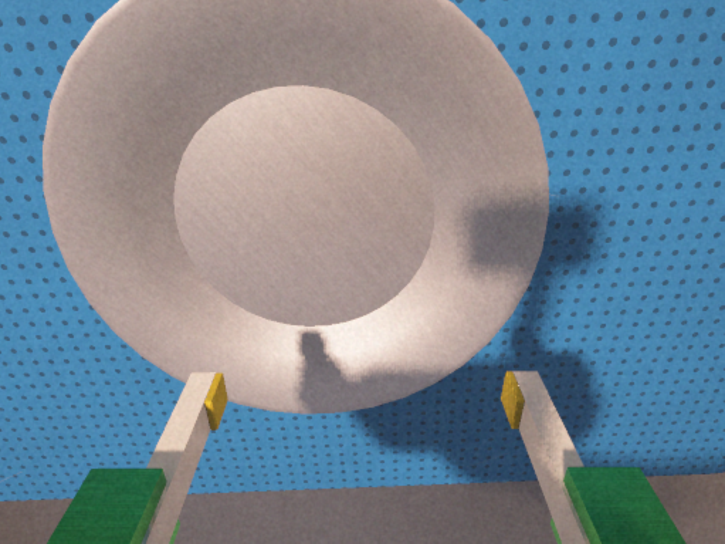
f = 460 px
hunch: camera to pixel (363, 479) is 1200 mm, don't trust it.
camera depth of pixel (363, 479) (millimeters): 314
